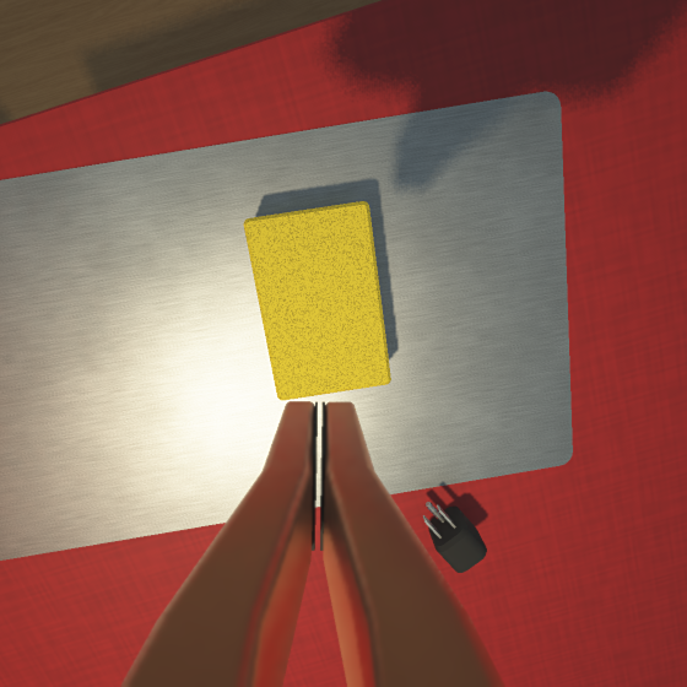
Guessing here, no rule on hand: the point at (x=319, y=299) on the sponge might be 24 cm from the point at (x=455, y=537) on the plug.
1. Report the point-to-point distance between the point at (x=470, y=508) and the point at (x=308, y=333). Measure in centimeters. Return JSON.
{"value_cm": 19.2}
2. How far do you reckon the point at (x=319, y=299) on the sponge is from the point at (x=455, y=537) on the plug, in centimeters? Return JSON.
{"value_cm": 19}
